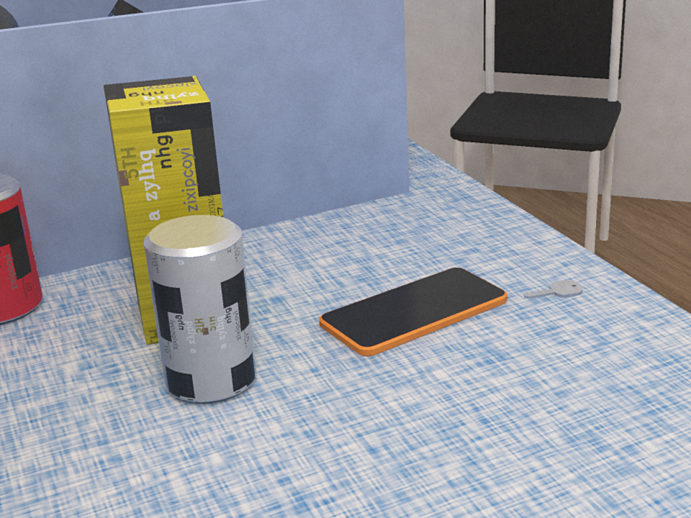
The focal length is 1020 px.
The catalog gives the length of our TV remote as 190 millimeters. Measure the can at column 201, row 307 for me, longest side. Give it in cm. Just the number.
13.3
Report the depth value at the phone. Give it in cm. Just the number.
83.4
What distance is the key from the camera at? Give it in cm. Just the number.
87.8
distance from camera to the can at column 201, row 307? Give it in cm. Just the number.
69.1
